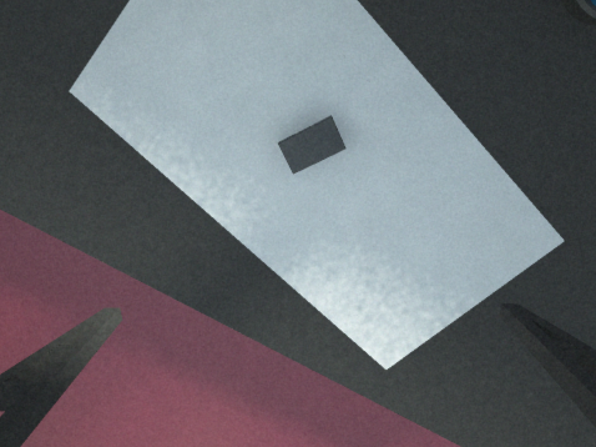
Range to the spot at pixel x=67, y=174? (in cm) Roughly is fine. 40 centimetres
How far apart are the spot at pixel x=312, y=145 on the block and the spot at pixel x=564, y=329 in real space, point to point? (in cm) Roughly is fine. 38 centimetres
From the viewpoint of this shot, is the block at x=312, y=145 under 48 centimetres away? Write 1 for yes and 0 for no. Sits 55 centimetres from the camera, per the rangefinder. 0
